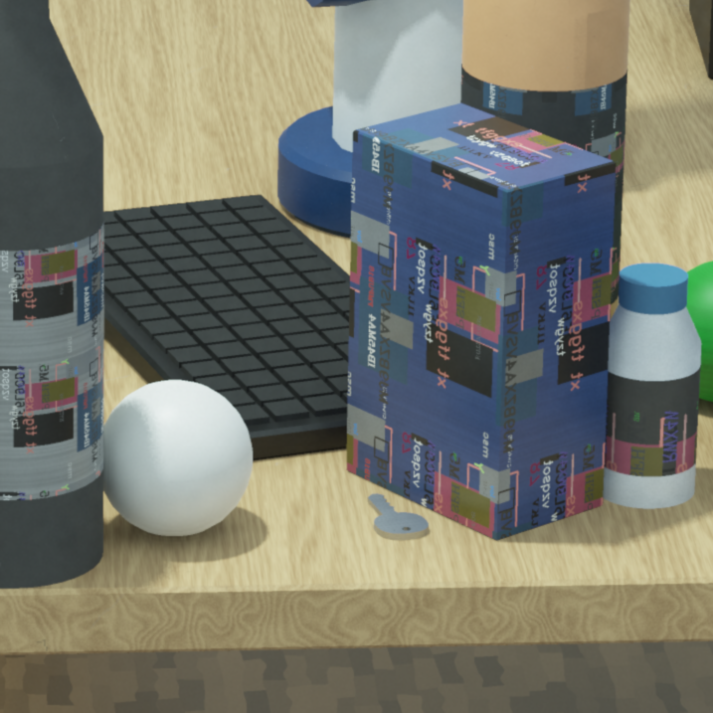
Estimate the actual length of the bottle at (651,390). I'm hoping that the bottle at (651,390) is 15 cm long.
Around 11 cm long.

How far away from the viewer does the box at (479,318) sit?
212 cm, roughly.

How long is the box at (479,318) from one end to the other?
18 cm or so.

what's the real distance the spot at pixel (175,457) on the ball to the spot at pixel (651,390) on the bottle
I get 21 cm.

